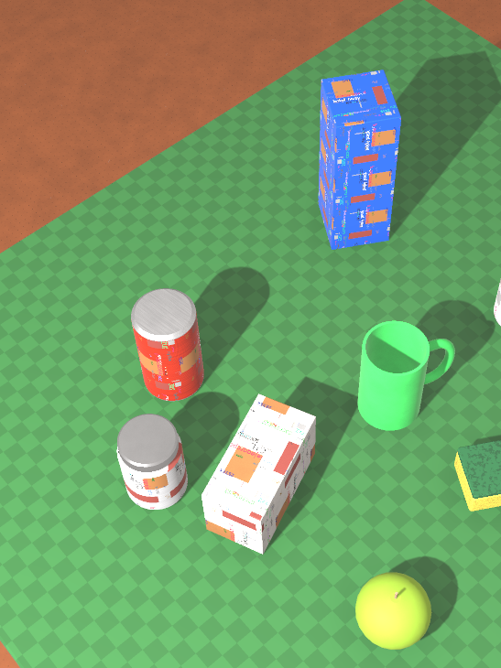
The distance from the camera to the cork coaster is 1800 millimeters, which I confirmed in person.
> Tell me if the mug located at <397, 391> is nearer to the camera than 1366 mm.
yes
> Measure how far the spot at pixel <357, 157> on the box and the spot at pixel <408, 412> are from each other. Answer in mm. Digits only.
277
